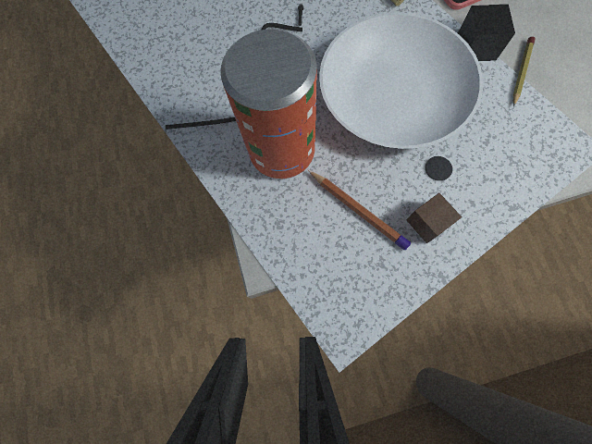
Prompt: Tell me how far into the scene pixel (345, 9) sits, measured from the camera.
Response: Around 0.397 meters.

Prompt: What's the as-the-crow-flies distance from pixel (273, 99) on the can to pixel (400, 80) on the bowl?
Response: Around 0.197 meters.

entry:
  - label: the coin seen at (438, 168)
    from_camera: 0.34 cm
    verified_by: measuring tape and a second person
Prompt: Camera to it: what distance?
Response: I think there's been a mix-up: it looks like 0.335 meters, not 0.34 cm.

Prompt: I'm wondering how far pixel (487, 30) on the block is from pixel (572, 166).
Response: Around 0.154 meters.

